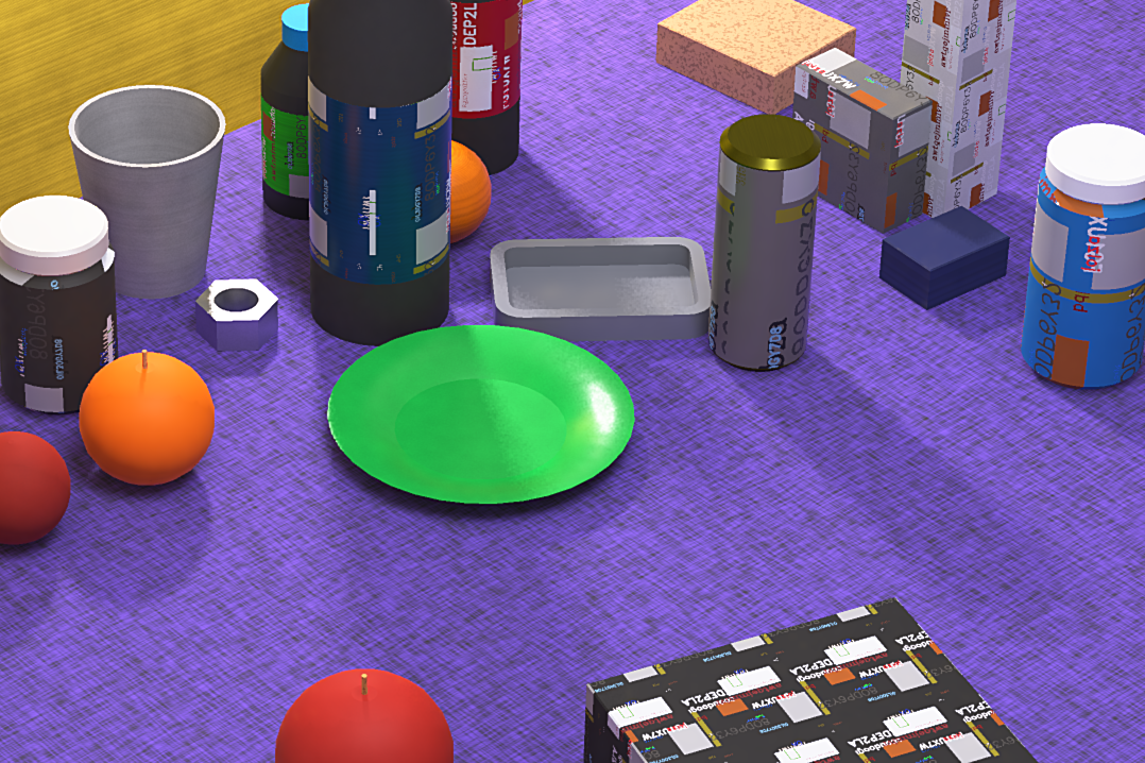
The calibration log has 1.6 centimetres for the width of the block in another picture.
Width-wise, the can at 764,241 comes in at 5 centimetres.
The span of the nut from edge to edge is 4 centimetres.
